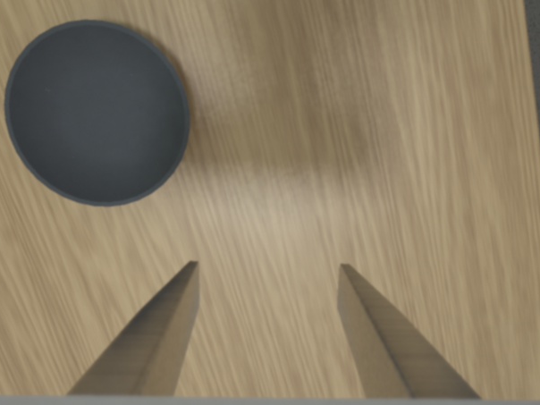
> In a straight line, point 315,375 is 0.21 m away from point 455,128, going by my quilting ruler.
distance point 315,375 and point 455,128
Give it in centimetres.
The stated value is 21 cm.
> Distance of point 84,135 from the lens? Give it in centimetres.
The depth is 30 cm.
